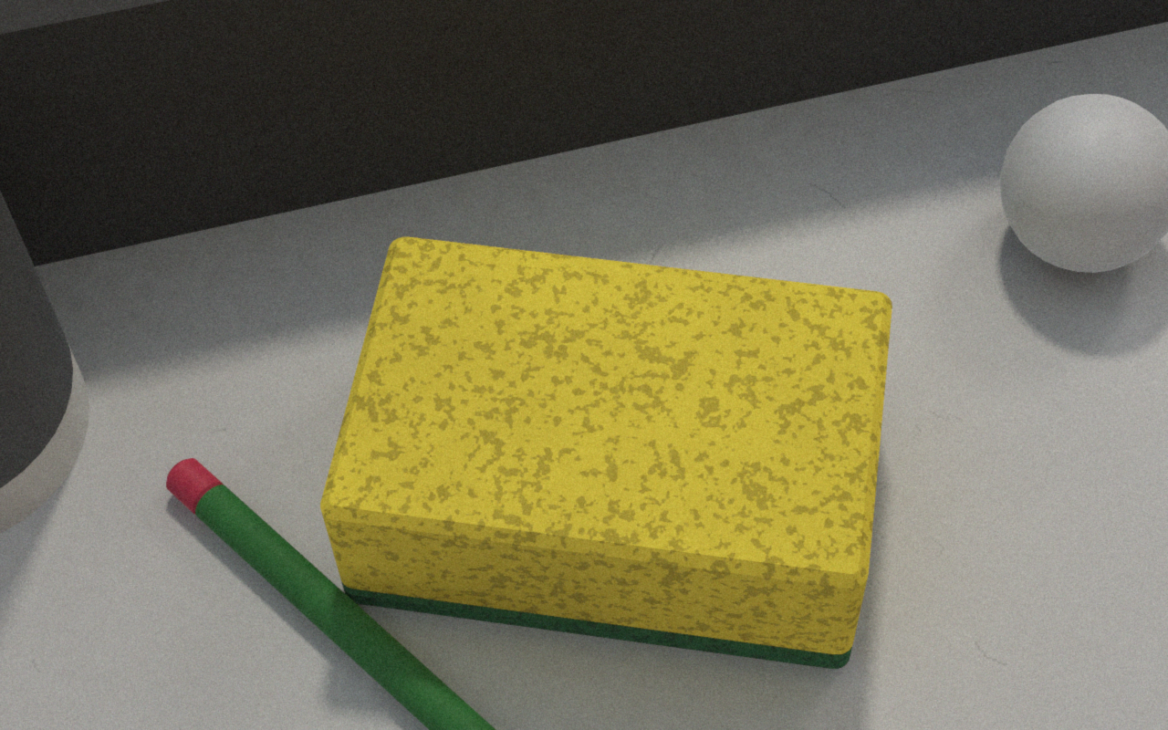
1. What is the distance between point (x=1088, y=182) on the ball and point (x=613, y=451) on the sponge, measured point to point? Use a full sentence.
Measured in 3D, the distance from point (x=1088, y=182) on the ball to point (x=613, y=451) on the sponge is 0.123 metres.
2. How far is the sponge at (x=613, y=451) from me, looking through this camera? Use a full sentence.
The sponge at (x=613, y=451) is at a depth of 0.372 metres.
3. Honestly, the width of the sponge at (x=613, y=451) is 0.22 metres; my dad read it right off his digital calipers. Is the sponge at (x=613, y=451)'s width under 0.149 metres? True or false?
False.
